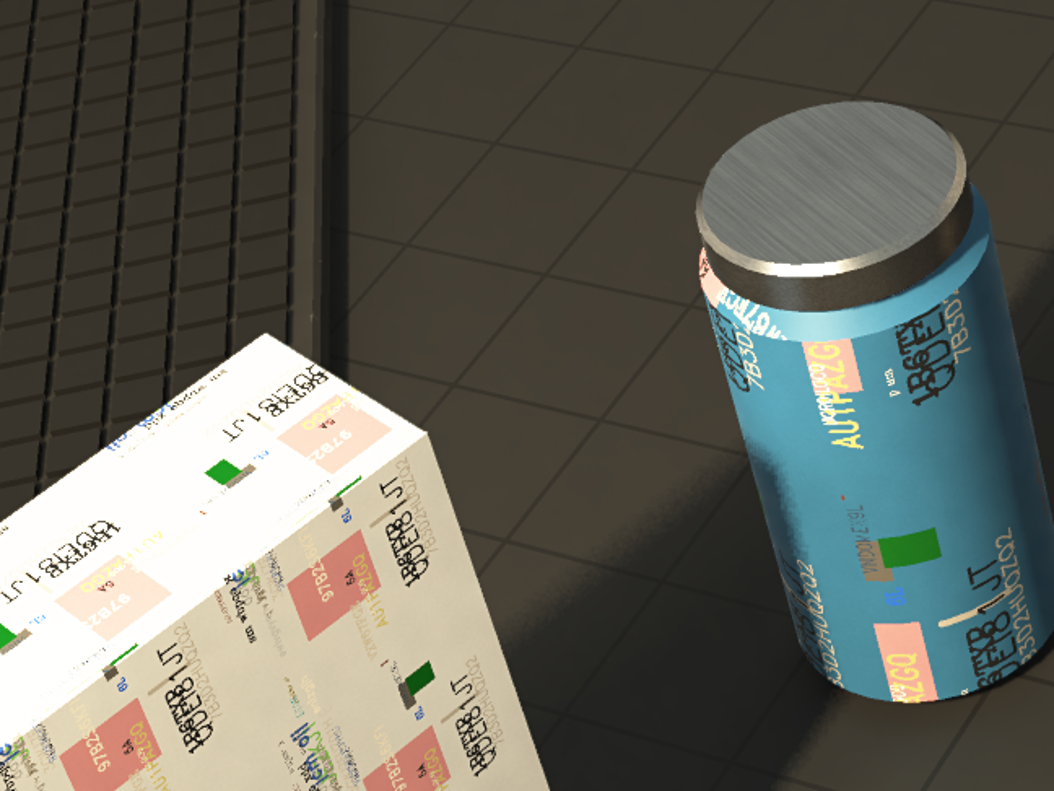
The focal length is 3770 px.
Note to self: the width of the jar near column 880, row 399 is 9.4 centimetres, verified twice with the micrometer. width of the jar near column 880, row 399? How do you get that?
True size: about 9.4 cm (as stated)
So the width is 9.4 cm.
